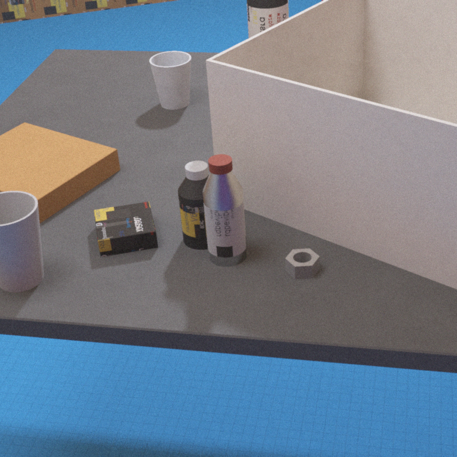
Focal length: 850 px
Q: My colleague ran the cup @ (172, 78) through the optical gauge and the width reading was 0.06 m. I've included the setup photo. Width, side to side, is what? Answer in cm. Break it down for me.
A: Real size = 6.0 cm (your figure)
So the width is 6.0 cm.
